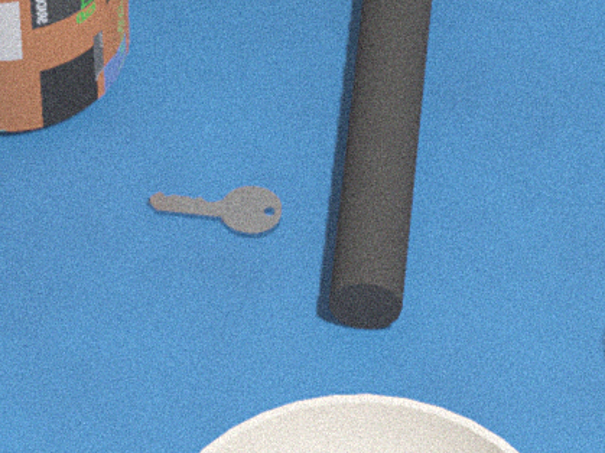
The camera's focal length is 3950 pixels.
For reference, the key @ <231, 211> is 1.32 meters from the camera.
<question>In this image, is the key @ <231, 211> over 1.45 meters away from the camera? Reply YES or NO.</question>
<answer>NO</answer>
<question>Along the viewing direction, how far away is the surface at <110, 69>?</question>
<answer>about 1.35 meters</answer>
